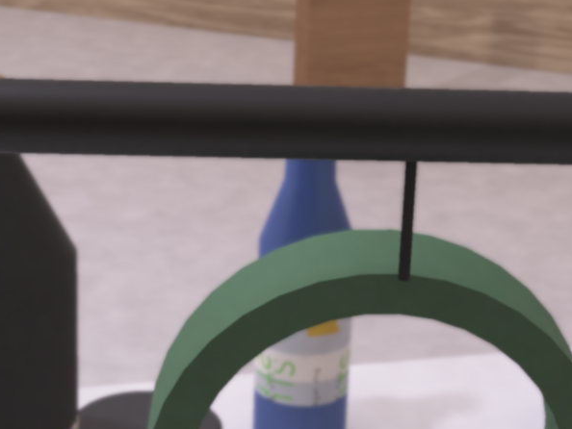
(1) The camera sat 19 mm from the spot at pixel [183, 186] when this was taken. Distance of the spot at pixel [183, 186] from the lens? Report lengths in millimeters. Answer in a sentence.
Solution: It looks closer to 3405 mm, so I'd double-check that 19 mm.
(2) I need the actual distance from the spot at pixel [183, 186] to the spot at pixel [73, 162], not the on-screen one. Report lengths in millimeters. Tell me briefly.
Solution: 272 mm
